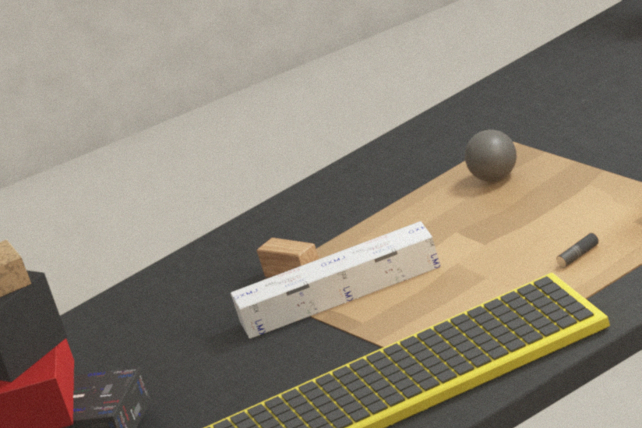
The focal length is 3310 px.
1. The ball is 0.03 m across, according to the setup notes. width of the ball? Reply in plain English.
The width across the ball works out to 0.03 m.
